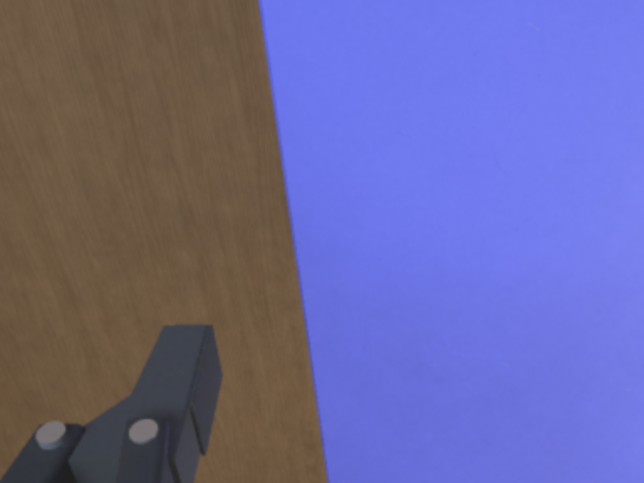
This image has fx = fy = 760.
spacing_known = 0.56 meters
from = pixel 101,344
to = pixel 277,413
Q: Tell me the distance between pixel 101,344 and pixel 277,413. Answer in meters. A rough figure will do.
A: 0.56 meters
